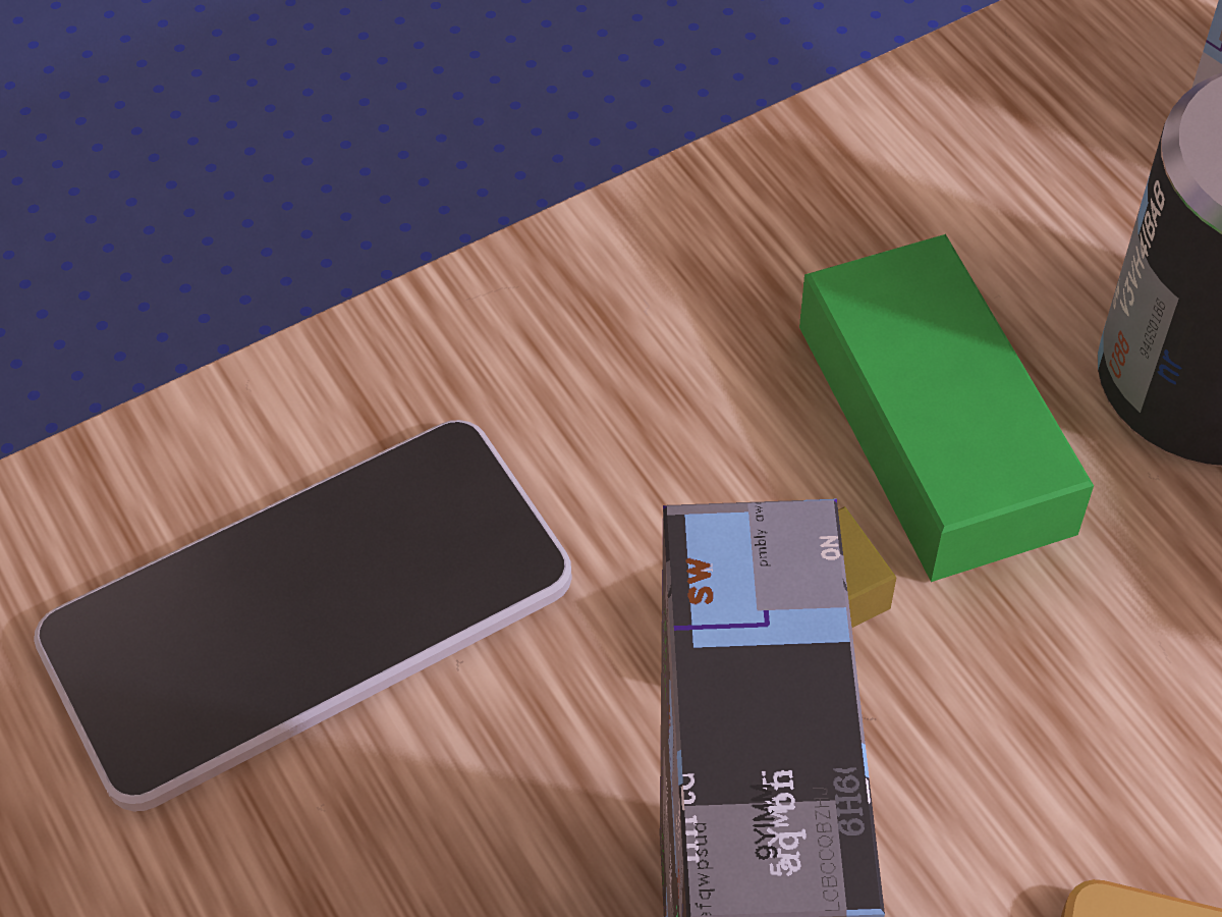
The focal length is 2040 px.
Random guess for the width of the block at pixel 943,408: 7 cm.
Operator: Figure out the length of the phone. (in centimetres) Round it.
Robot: 15 cm
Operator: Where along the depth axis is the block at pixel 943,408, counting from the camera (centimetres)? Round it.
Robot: 63 cm
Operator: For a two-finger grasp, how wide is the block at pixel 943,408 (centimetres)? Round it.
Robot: 6 cm
